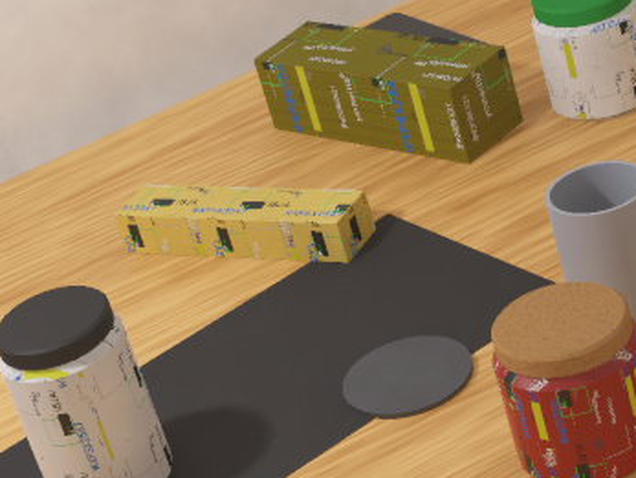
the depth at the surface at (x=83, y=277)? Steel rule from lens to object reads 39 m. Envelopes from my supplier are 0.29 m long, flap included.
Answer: That 39 m doesn't fit this picture. I'd estimate 1.63 m.
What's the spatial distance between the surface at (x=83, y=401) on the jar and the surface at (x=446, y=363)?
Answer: Straight line: 0.24 m.
